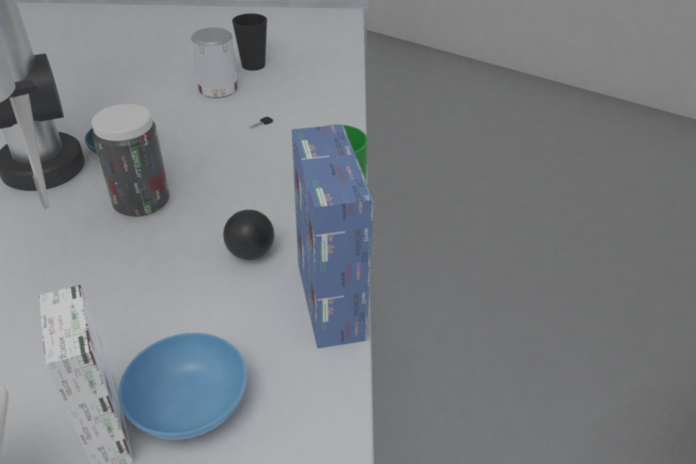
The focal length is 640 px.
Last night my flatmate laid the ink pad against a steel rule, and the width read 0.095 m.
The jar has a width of 0.082 m.
